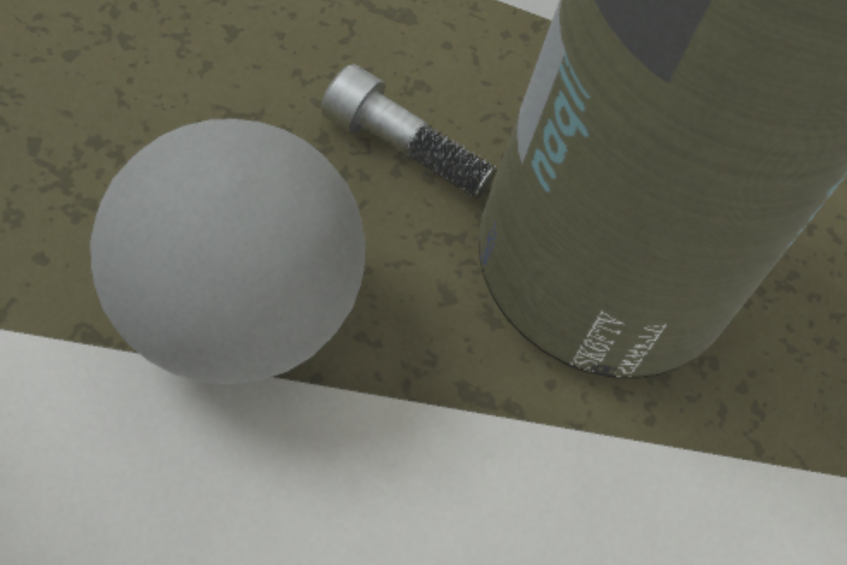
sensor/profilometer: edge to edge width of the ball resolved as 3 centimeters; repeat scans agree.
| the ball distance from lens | 12 centimeters |
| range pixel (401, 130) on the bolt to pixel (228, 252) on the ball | 5 centimeters |
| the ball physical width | 3 centimeters |
